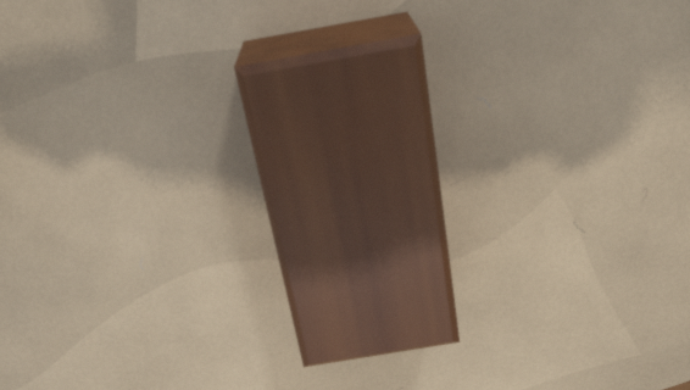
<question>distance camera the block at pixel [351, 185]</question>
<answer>14.1 centimetres.</answer>
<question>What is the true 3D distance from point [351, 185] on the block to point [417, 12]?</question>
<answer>3.8 centimetres.</answer>
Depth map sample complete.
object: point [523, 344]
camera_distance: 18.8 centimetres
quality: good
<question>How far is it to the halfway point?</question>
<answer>9.4 centimetres.</answer>
